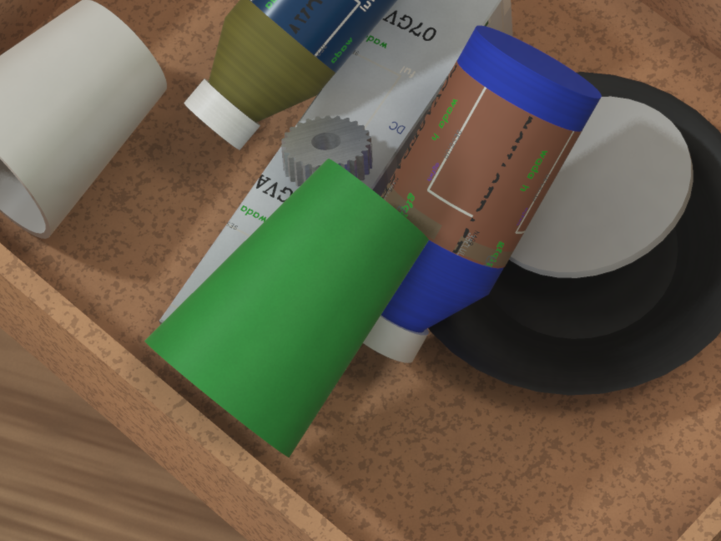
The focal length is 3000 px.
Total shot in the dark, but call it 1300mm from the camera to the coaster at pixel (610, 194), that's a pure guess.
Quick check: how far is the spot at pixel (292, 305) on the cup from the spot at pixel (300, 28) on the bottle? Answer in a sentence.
I'd say 145mm.
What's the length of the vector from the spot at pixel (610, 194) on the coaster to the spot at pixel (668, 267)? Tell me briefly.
Approximately 41mm.
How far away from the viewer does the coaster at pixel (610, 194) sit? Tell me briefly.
1216mm or so.
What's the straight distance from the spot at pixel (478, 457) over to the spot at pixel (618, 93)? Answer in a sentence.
The distance is about 168mm.
